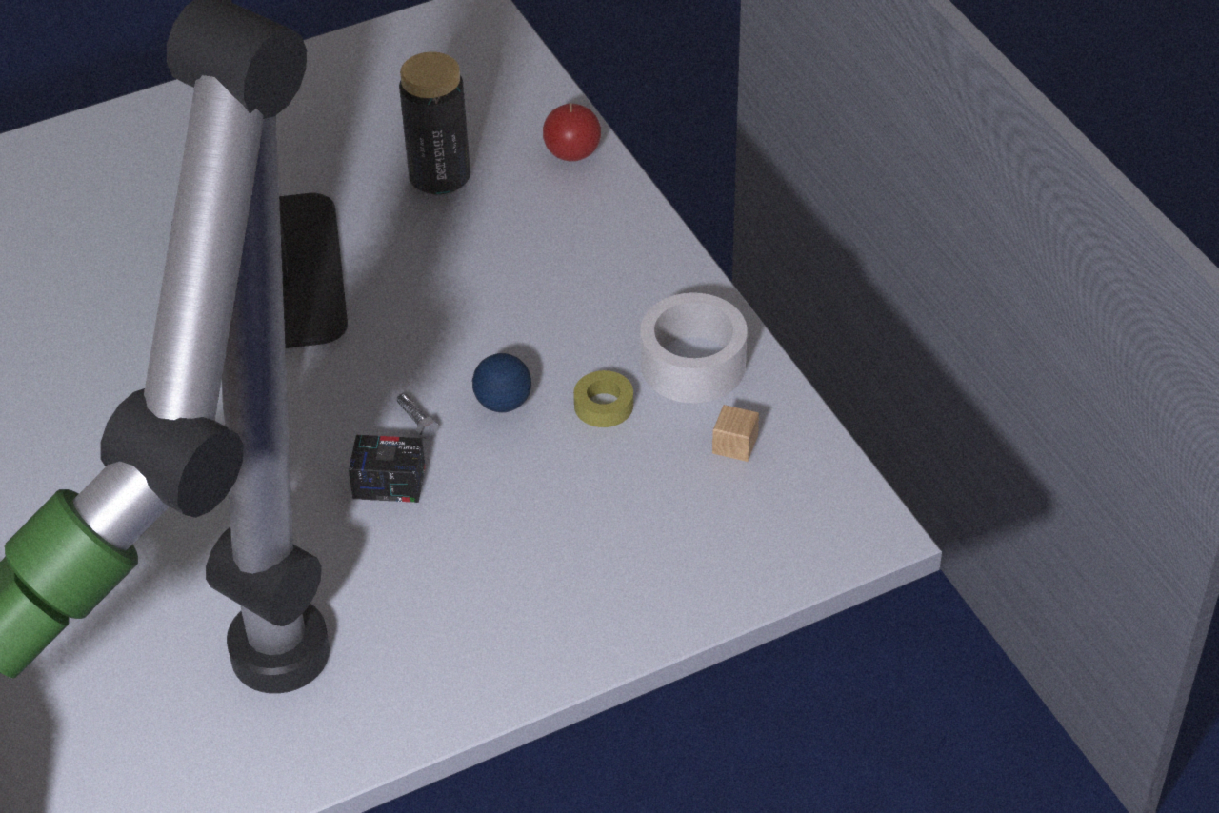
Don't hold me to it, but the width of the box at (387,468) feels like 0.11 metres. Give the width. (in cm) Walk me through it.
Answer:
Depth: about 206.1 cm
Edges: (350, 466), (424, 470)
Size in the image = sqrt((424 - 350)^2 + (470 - 466)^2) = 74 px
Focal length: about 2260 px
Real size = depth * size in the image / focal length = 206.1 * 74 / 2260 = 6.7 cm
